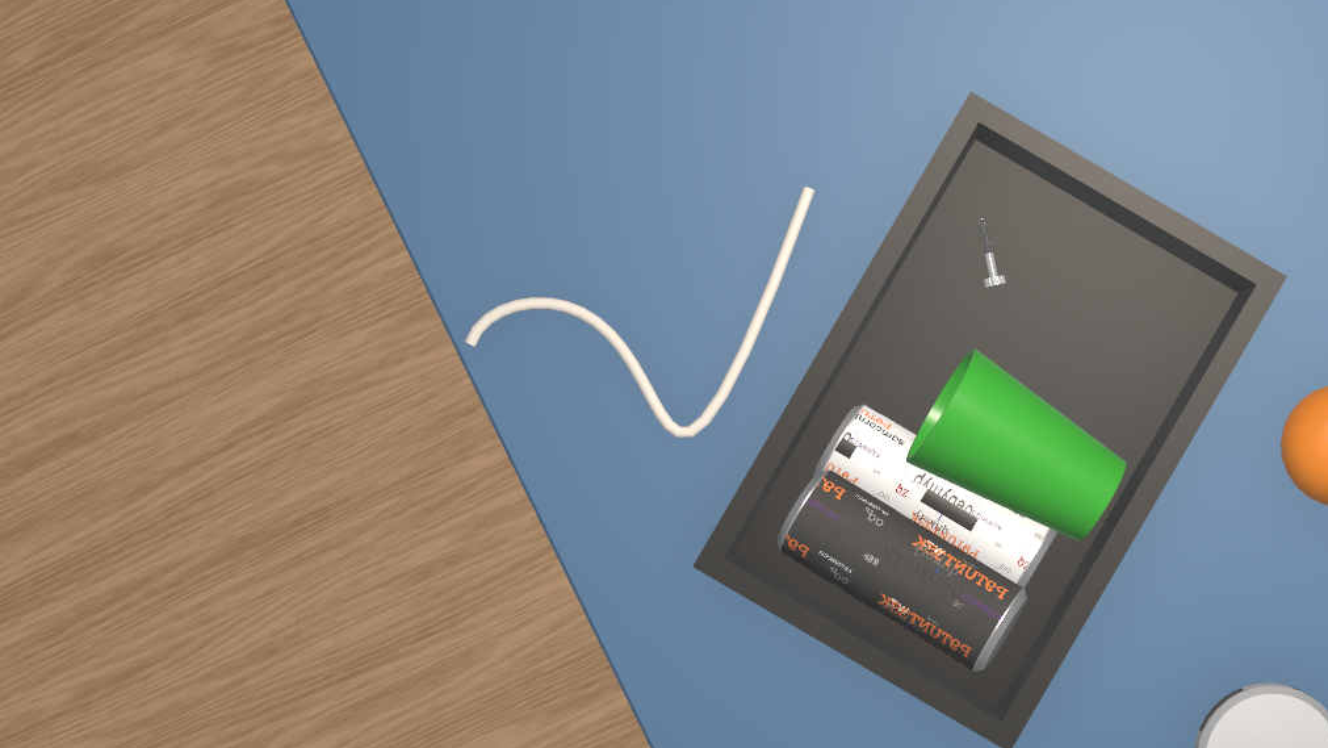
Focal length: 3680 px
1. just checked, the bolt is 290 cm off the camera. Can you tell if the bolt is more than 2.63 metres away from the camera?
yes
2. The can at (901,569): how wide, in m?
~0.07 metres
